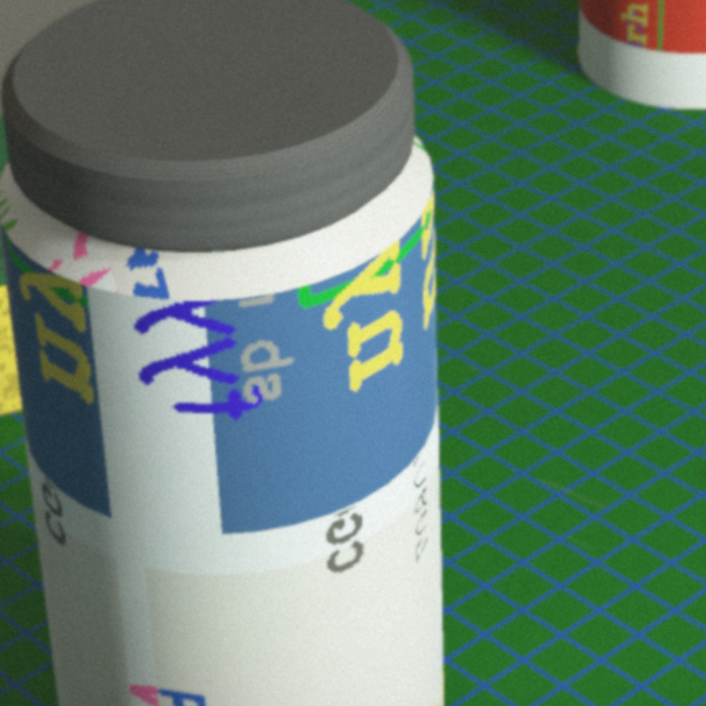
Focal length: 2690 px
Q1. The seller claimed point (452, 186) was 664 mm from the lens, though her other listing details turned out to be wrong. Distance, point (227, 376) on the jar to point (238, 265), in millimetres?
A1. 17

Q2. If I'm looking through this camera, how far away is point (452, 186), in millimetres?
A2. 629

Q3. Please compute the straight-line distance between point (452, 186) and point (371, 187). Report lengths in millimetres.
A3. 244

